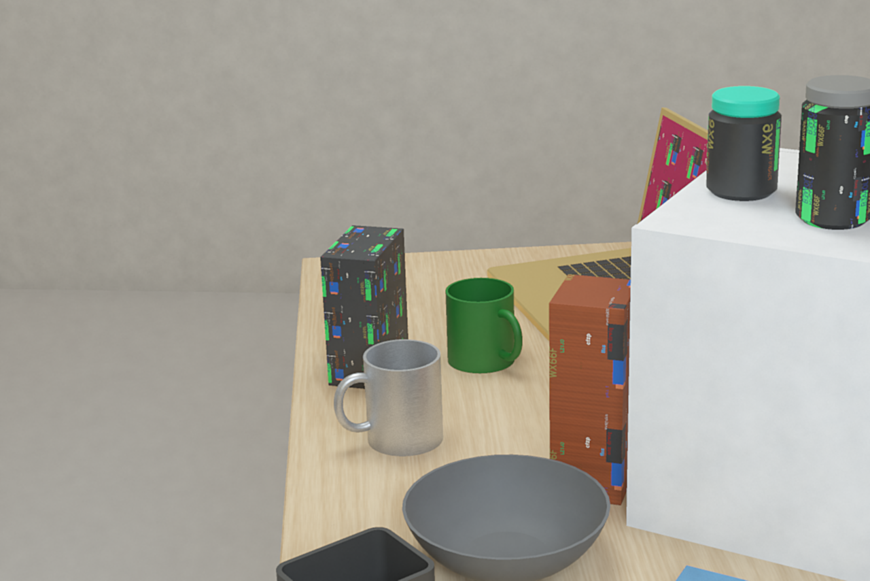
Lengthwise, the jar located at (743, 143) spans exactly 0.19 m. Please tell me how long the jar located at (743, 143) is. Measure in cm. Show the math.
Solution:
True span = 19.0 cm (your figure)
There's nothing to calculate: the length is 19.0 cm.
